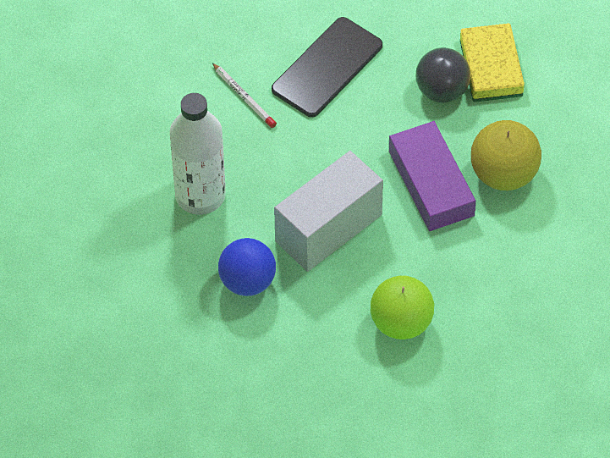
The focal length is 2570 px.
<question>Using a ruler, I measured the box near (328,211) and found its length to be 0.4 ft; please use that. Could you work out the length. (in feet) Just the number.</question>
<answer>0.4</answer>
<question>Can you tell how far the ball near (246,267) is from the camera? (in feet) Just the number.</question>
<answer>8.4</answer>
